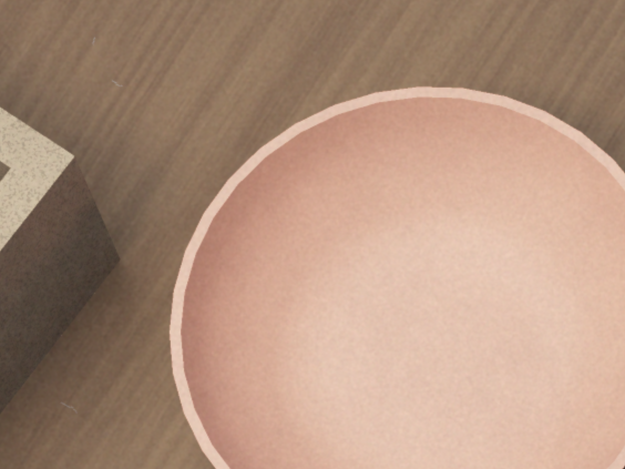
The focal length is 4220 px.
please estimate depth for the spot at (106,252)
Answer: ~118.1cm.
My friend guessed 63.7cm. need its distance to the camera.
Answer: ~118.1cm.
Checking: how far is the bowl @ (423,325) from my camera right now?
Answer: ~117cm.
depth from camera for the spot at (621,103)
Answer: ~119.2cm.
